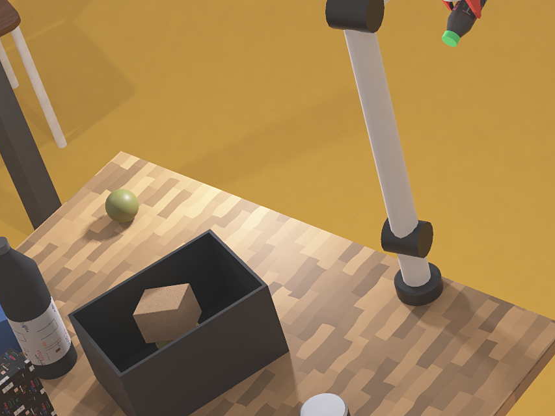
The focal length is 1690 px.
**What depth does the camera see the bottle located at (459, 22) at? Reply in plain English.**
It's about 3.01 metres away.

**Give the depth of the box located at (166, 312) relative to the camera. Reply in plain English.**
2.93 metres from the camera.

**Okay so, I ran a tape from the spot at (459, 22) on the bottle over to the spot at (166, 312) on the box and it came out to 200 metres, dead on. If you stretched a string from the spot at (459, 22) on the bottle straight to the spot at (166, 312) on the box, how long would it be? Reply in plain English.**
It looks closer to 0.73 metres, so I'd double-check that 200 metres.

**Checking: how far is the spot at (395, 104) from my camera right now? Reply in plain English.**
Estimated at 4.68 metres.

